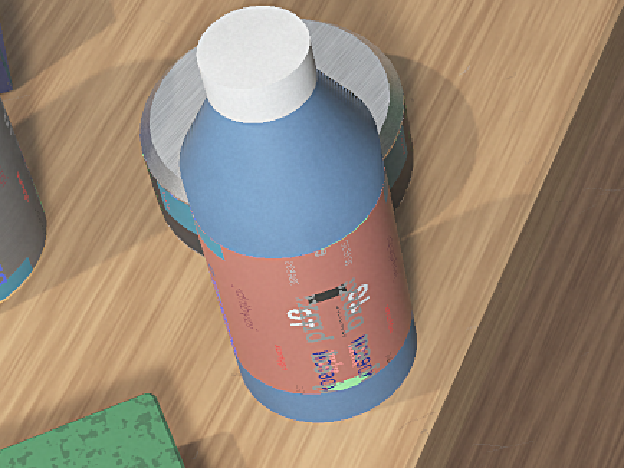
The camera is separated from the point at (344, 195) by 58.3 cm.
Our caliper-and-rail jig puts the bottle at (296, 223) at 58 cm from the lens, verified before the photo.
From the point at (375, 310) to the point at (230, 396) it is 6.5 cm.
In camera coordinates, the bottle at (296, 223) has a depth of 58 cm.
